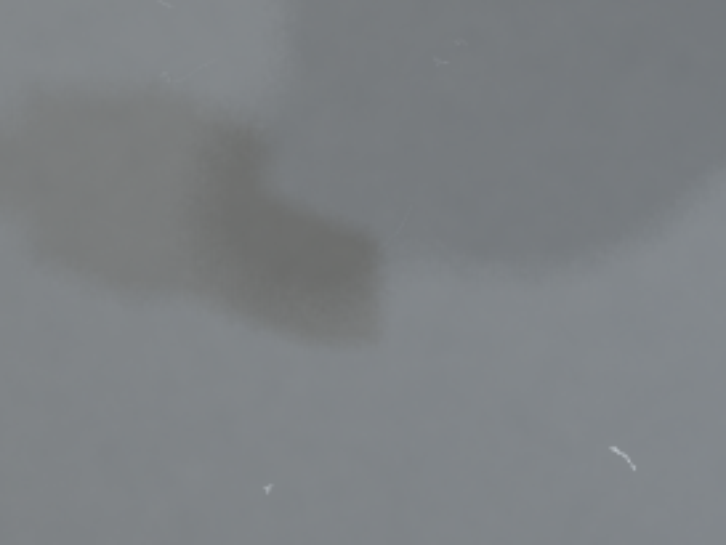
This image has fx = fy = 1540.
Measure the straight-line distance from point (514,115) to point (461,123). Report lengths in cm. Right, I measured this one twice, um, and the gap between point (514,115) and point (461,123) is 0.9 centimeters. 0.9 centimeters
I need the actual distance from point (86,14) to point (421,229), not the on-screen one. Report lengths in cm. It comes to 6.5 centimeters.
